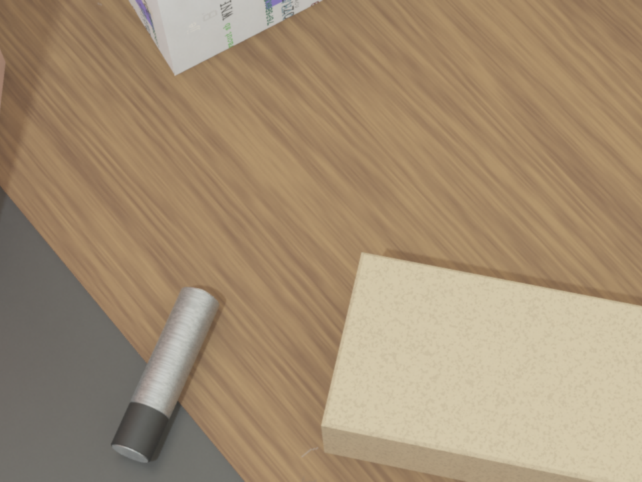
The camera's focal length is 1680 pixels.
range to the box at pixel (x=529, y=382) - 39.4 centimeters.
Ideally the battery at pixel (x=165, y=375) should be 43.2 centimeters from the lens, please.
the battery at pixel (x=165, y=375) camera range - 41.2 centimeters.
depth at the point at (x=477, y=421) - 39 centimeters.
